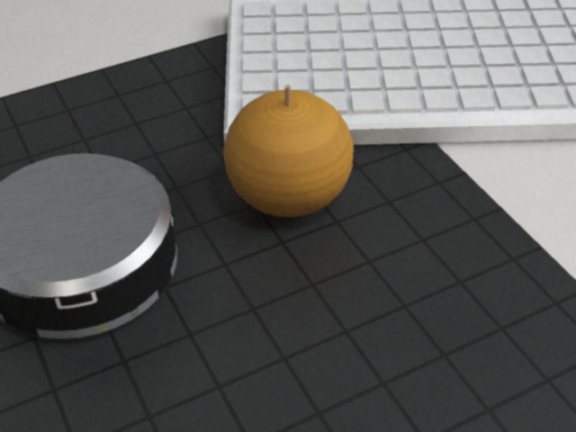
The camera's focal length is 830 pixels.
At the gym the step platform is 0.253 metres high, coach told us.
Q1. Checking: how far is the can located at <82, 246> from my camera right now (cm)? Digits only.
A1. 33.3

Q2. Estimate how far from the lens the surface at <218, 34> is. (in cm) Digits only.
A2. 50.9

